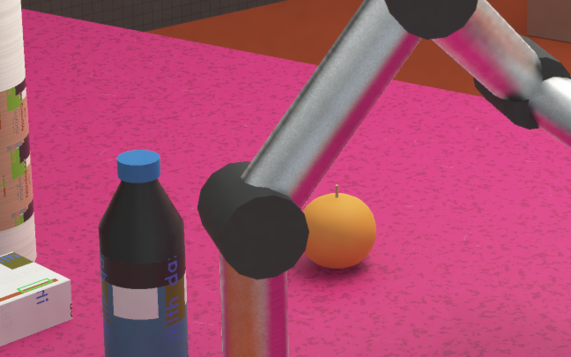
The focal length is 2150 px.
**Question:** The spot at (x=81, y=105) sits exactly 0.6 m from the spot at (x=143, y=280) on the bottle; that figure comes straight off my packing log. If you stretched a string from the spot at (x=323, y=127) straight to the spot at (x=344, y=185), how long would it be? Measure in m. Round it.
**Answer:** 0.6 m.

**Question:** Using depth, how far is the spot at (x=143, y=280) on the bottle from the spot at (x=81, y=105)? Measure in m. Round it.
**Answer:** 0.6 m.

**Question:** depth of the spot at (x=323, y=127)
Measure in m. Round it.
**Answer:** 1.3 m.

